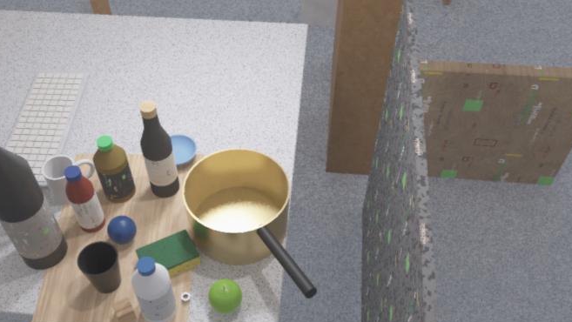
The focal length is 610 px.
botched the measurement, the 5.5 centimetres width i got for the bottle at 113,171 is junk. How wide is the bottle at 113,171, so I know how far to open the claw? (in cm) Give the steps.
Distance ≈ 119.1 cm
Opposite edges: (98, 174), (128, 163)
Apparent size = √((128 − 98)² + (174 − 163)²) = 32 px
True size = distance × apparent size ÷ focal length = 119.1 × 32 ÷ 610 = 6.2 cm
